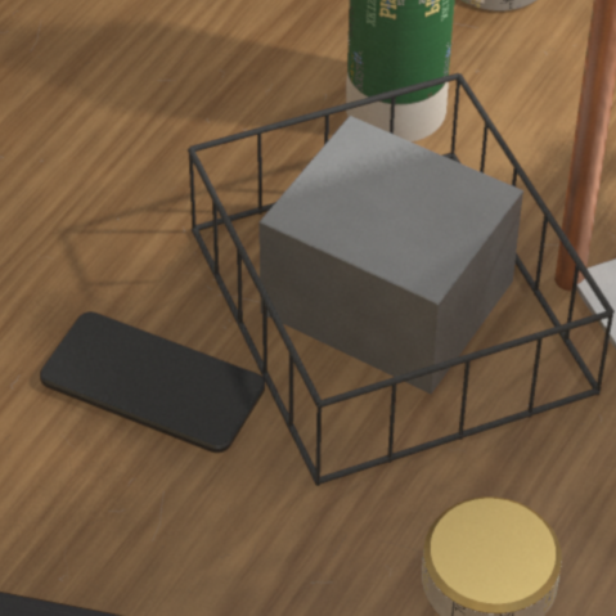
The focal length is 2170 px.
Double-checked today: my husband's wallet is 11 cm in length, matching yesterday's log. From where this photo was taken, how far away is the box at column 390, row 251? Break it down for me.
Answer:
Real size ≈ 17.1 cm
Endpoints: (279, 199), (497, 301)
Size in the image = √((497 − 279)² + (301 − 199)²) = 241 px
Depth = focal length × real size / size in the image = 2170 × 17.1 / 241 = 154.0 cm
